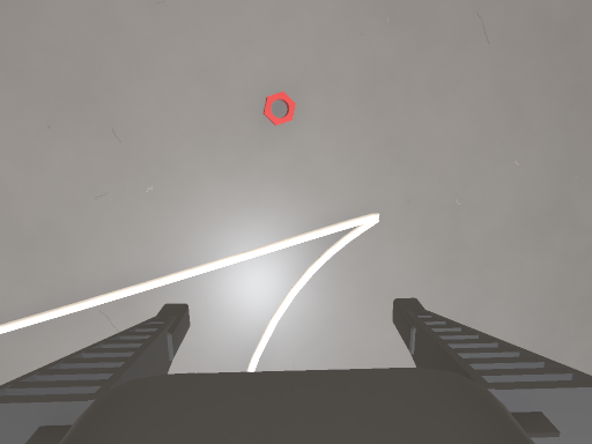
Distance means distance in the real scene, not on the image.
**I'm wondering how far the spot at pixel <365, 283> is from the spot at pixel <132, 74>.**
22.6 centimetres

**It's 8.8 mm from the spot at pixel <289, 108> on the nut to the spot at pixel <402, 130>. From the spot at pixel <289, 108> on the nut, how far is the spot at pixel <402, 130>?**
I think there's been a mix-up: it looks like 8.8 centimetres, not 8.8 mm.

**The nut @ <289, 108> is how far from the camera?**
24.5 centimetres

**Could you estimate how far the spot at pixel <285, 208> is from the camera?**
27.2 centimetres

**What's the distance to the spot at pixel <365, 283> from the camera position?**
30 centimetres

